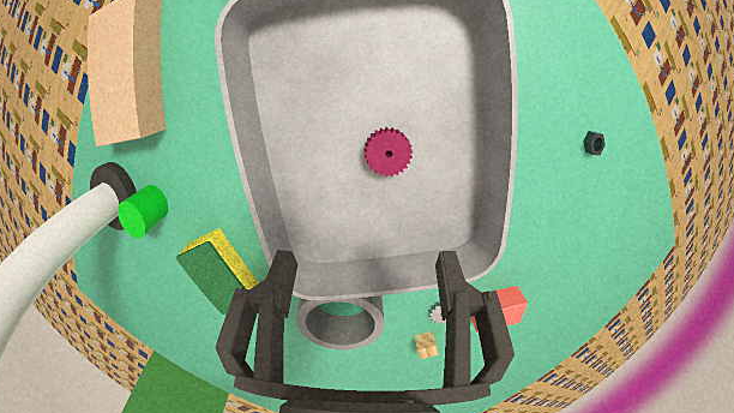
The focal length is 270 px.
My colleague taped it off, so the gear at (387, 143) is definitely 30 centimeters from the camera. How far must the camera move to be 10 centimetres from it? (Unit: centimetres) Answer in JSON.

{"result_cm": 20}

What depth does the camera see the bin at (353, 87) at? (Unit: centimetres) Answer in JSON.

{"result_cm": 29.4}

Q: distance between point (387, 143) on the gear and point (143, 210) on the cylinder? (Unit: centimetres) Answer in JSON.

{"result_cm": 35.3}

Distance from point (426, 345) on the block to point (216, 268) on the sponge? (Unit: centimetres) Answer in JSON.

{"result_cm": 38.9}

